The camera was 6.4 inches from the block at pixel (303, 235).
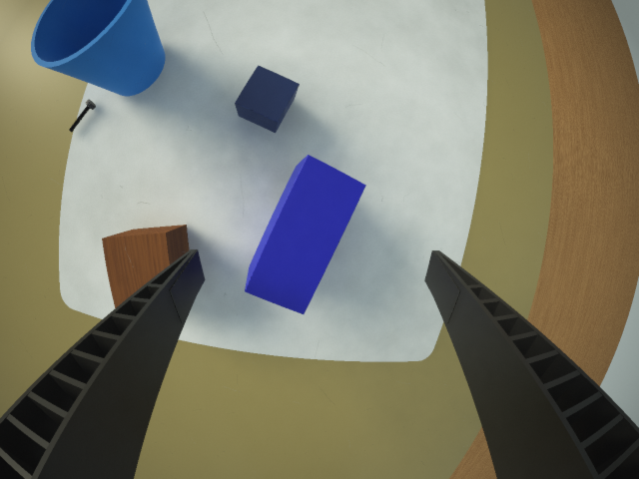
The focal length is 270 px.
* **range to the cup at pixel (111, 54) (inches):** 4.1
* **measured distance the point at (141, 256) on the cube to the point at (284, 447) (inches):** 10.7
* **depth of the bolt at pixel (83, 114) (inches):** 6.4
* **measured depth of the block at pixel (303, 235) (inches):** 6.4
